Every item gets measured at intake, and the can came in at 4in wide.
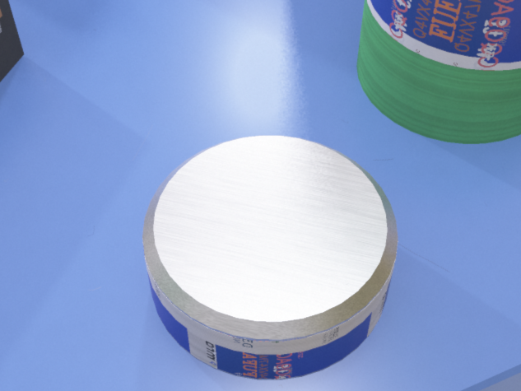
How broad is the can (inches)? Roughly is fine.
4in.
